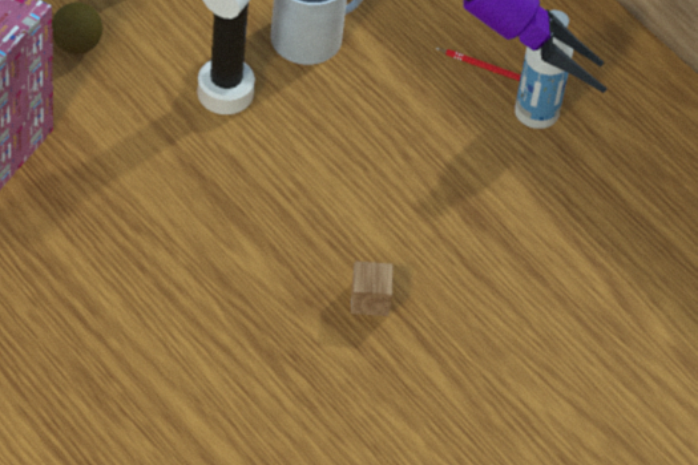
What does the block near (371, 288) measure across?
approx. 0.04 meters
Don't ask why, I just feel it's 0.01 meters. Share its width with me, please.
approx. 0.04 meters
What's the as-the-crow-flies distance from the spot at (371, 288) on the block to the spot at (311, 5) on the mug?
approx. 0.38 meters
